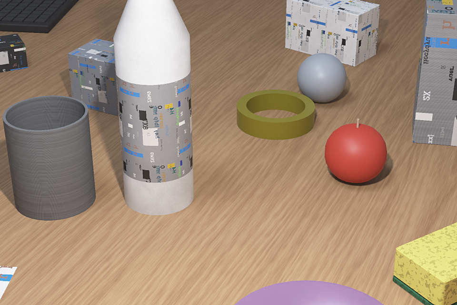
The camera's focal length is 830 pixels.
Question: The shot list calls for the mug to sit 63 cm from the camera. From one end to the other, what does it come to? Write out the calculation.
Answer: Distance ~ 88.7 cm
Opposite edges: (42, 96), (60, 219)
Size in the image = sqrt((60 - 42)**2 + (219 - 96)**2) = 124 px
True size = distance * size in the image / focal length = 88.7 * 124 / 830 = 13.3 cm
